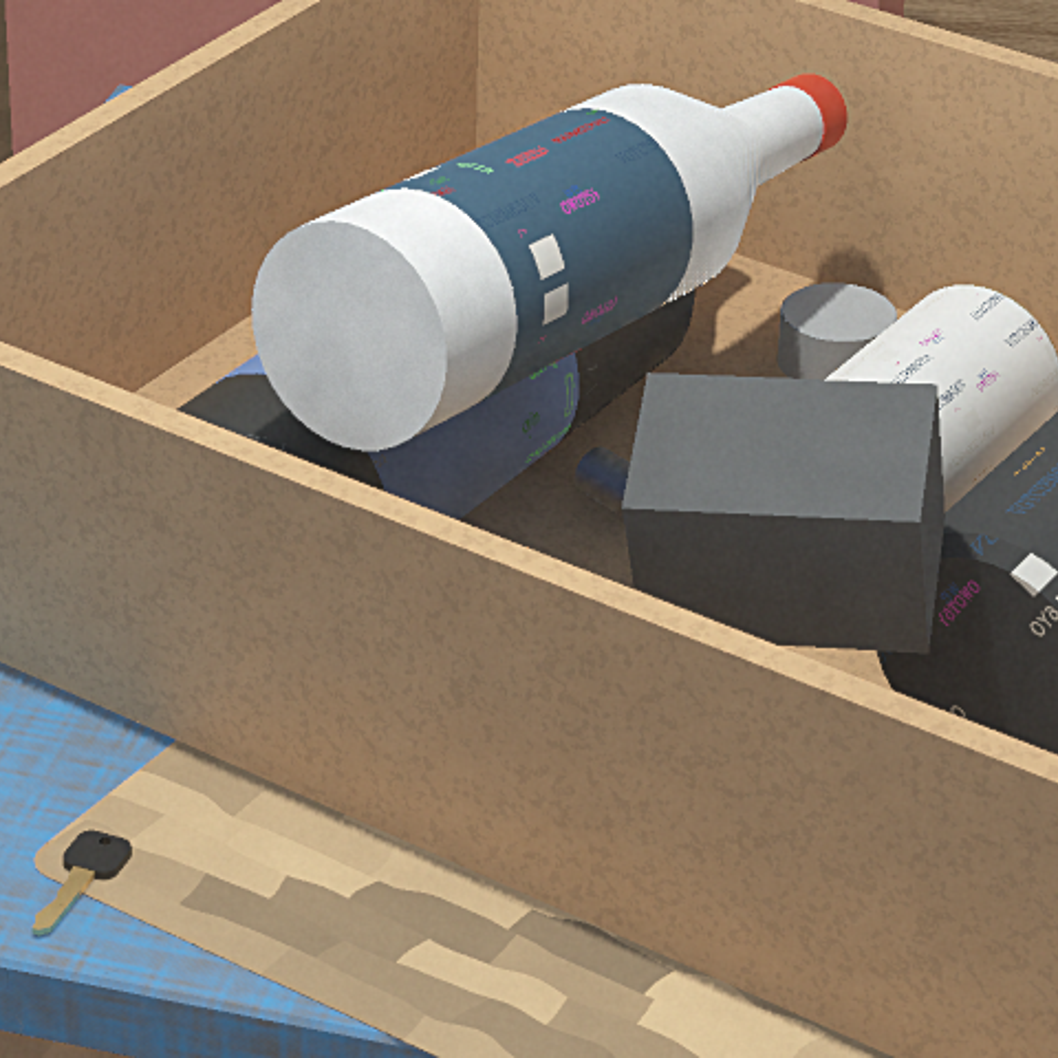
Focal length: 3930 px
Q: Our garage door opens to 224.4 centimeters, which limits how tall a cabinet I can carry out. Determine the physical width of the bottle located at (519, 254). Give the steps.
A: Distance ≈ 131.3 cm
Edges: (505, 137), (604, 336)
Apparent size = √((604 − 505)² + (336 − 137)²) = 222 px
Real size = distance × apparent size / focal length = 131.3 × 222 / 3930 = 7.4 cm
